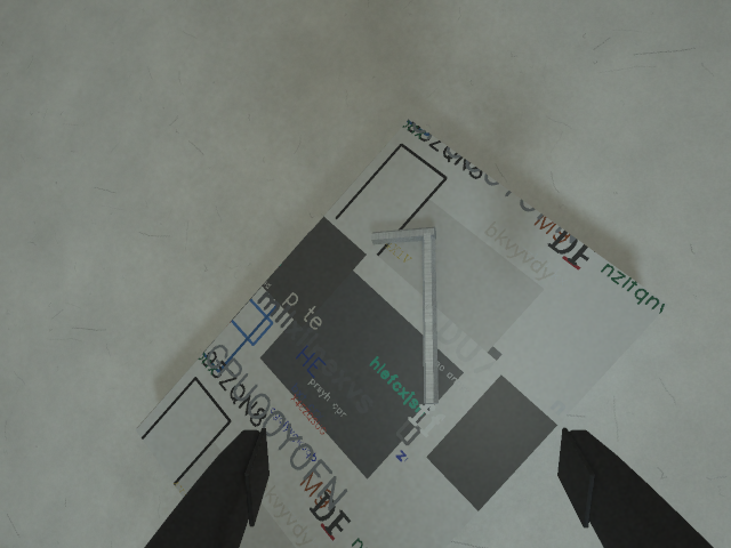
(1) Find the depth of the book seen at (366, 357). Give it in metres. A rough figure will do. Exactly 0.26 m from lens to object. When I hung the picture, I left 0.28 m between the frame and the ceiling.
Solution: 0.26
